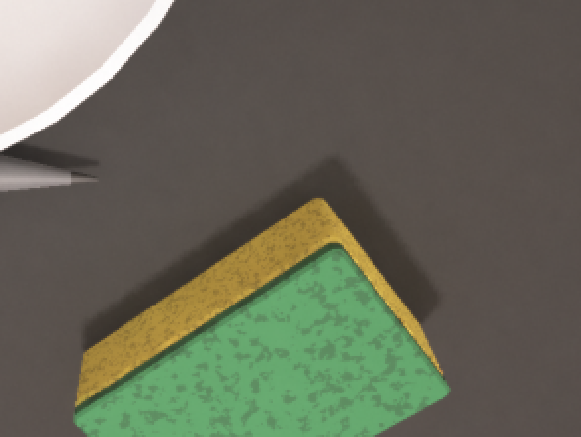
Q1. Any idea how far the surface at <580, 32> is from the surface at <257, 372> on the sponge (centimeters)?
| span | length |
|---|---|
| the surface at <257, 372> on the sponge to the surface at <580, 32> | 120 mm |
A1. 12

